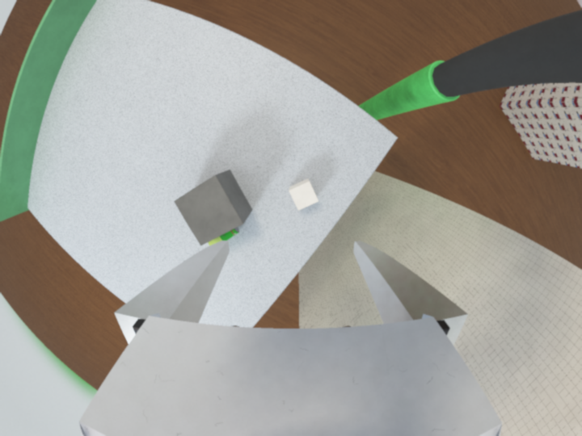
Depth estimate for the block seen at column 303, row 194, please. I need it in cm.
43.1

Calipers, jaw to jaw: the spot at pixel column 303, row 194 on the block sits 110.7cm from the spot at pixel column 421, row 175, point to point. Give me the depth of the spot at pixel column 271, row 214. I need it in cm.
44.2

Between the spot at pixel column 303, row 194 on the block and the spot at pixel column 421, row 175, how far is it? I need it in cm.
110.7

